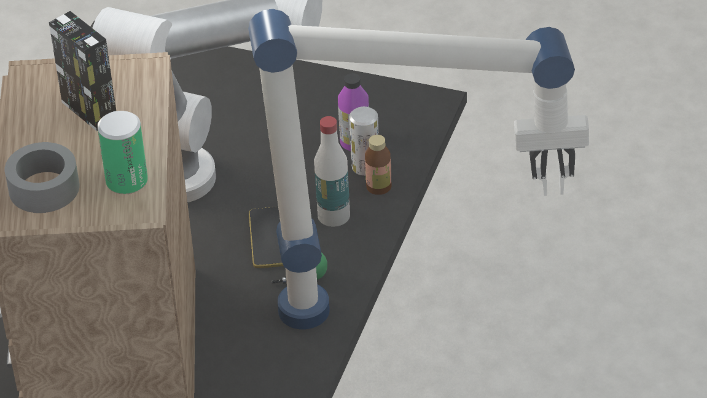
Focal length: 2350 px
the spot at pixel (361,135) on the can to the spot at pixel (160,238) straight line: 0.81 m.
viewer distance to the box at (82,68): 3.69 m.
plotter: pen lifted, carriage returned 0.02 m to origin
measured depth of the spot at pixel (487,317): 5.2 m.
